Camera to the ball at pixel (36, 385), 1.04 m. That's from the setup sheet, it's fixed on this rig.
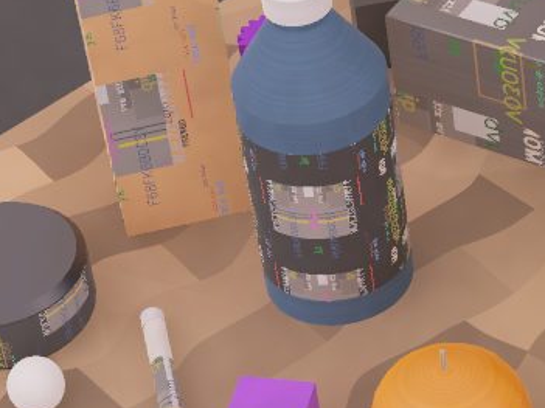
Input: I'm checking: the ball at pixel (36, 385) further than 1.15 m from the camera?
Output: Nope.
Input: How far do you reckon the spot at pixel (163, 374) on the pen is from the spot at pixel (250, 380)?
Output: 0.05 m.
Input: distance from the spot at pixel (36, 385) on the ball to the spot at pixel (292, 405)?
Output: 0.1 m.
